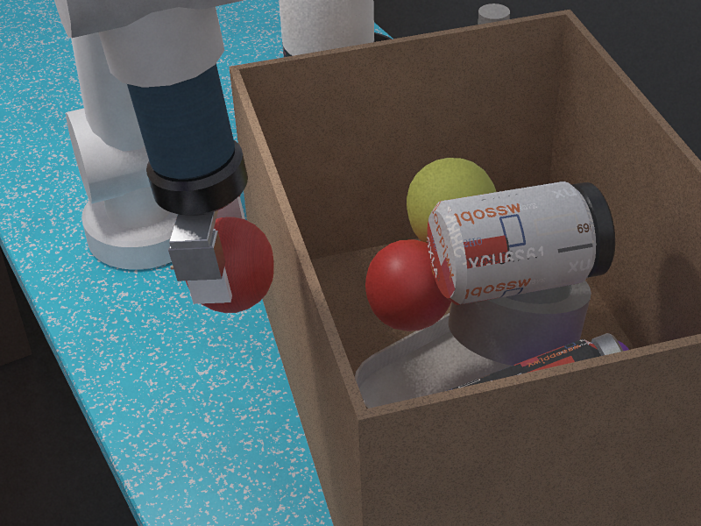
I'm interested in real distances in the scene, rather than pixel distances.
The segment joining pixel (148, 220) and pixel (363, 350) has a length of 24.6 cm.
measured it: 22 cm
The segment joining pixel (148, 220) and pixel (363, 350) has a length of 22 cm.
